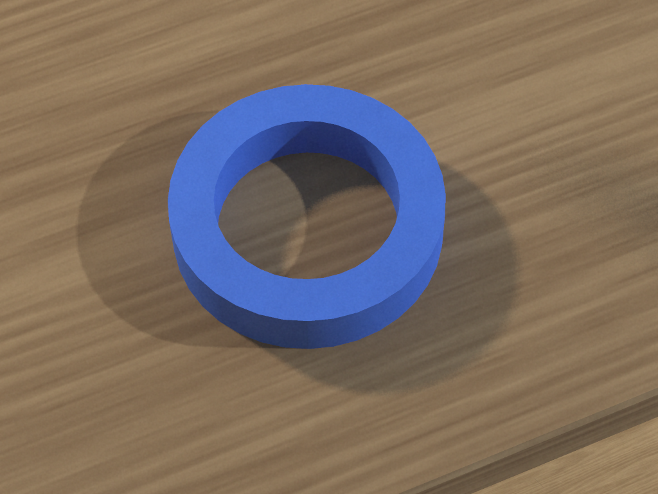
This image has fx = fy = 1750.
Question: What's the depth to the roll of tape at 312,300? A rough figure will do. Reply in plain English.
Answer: About 69 cm.

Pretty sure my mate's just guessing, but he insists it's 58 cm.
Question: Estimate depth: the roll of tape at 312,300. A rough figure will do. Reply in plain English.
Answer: 69 cm or so.

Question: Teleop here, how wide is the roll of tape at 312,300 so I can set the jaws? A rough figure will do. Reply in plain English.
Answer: About 11 cm.

